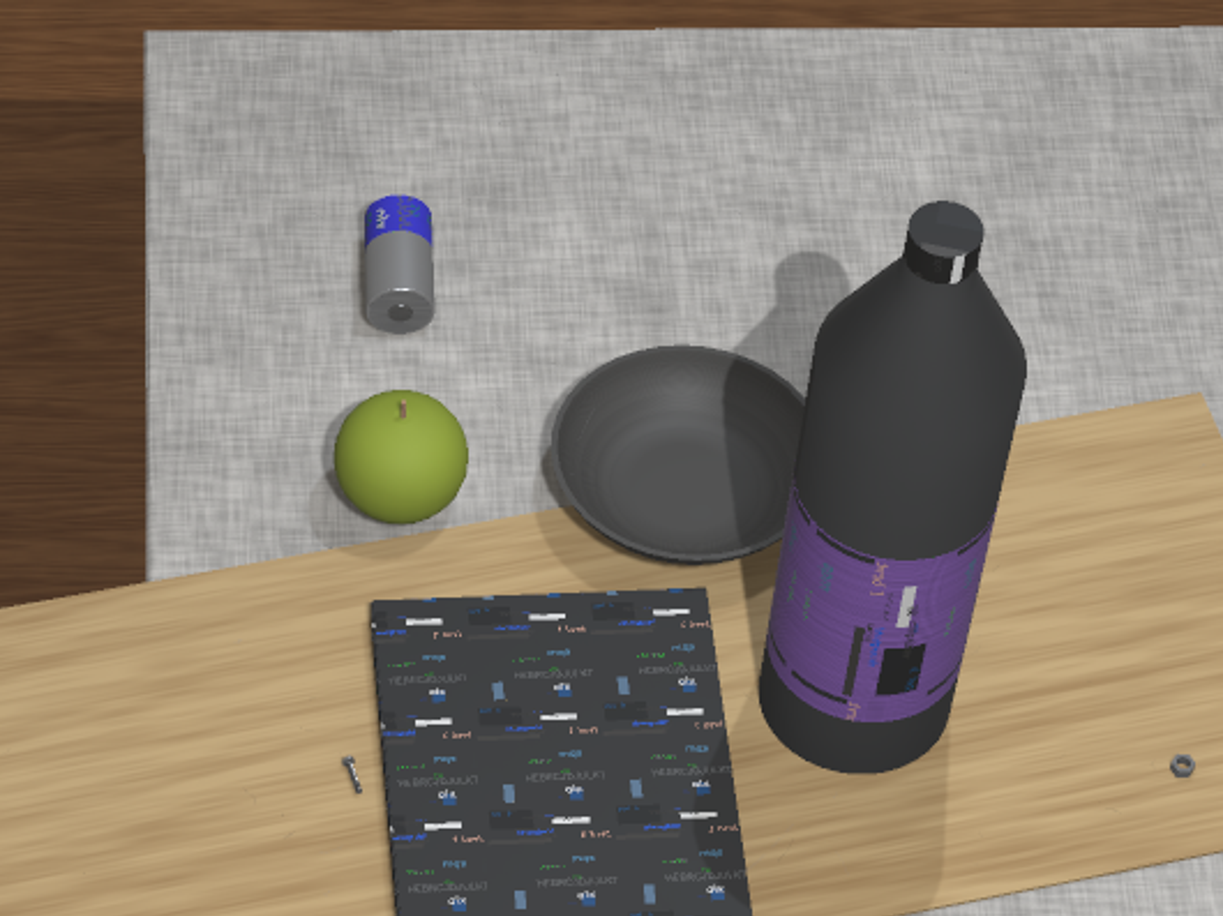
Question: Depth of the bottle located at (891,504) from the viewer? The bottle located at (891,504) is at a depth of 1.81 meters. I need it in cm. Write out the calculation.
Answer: Distance from the camera = 181.0 cm (given)
So the depth is 181.0 cm.
